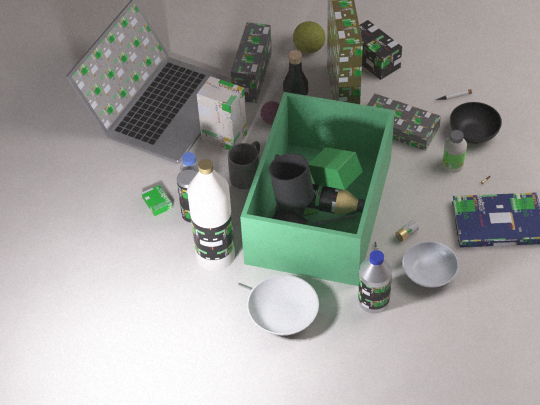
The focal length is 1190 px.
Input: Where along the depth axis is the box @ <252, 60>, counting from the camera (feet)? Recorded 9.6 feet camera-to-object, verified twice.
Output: 9.6 feet
